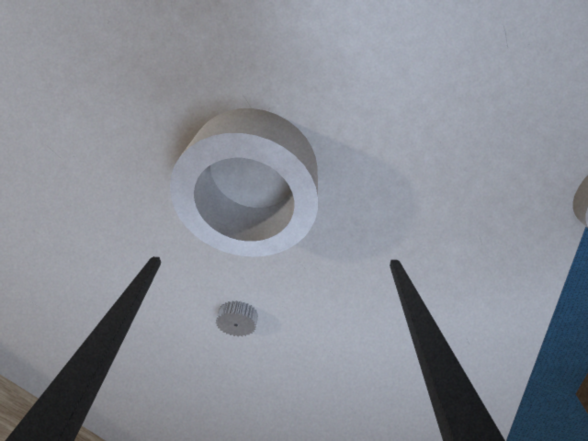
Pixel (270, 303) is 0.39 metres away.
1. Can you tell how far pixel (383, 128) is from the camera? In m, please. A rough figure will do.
0.25 metres.
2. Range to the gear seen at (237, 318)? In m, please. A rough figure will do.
0.38 metres.
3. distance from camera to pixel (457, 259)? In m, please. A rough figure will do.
0.33 metres.
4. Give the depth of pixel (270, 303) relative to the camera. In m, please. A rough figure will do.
0.39 metres.
